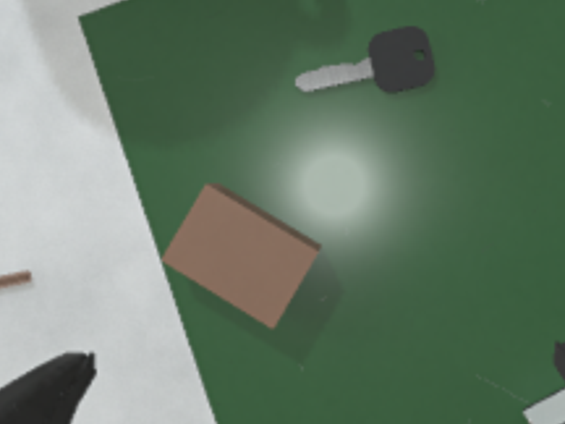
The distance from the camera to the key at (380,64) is 25.6 centimetres.
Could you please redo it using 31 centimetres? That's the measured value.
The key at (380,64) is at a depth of 31 centimetres.
